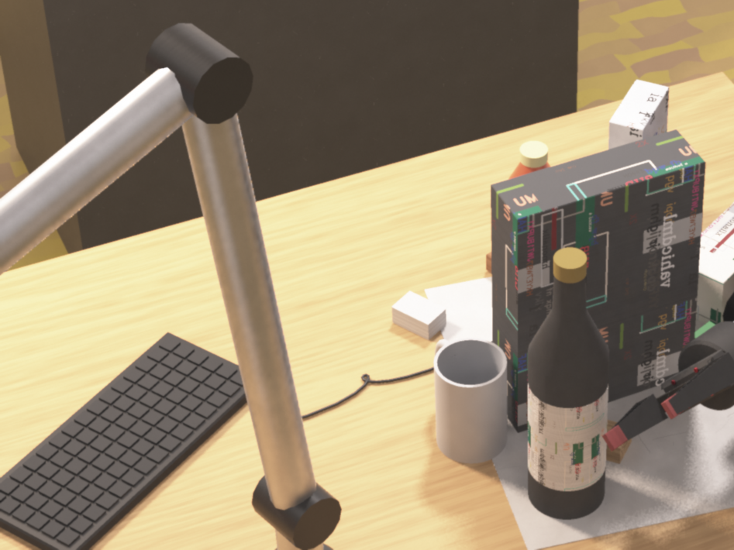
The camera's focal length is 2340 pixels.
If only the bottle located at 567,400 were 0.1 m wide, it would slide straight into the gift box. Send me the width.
0.07 m

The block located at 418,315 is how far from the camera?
2.47 m

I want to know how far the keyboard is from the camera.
2.33 m

